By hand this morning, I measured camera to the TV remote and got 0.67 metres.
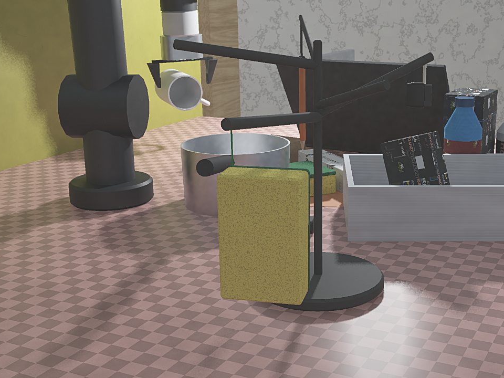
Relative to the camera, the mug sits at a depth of 1.603 metres.
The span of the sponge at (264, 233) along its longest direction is 0.118 metres.
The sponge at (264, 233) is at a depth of 0.631 metres.
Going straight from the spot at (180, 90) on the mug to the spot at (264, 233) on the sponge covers 1.032 metres.
